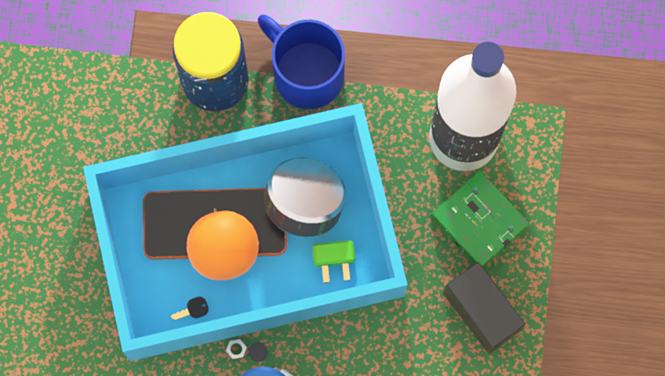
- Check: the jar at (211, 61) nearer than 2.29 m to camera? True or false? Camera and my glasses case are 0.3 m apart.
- True
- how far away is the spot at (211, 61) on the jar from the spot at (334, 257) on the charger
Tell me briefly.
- Roughly 0.25 m.
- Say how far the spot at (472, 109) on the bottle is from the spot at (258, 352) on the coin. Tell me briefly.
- Close to 0.37 m.
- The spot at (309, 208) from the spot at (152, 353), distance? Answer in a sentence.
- They're about 0.23 m apart.
